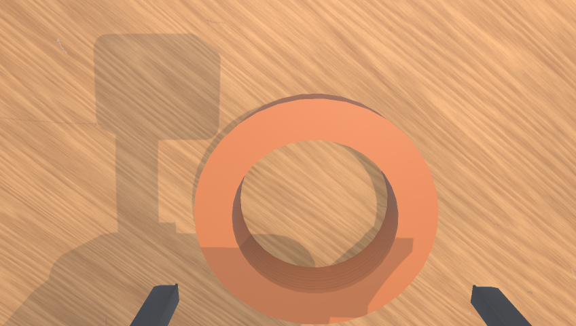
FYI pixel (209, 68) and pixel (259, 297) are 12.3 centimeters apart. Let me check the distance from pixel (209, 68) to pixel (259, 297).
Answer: 12.3 centimeters
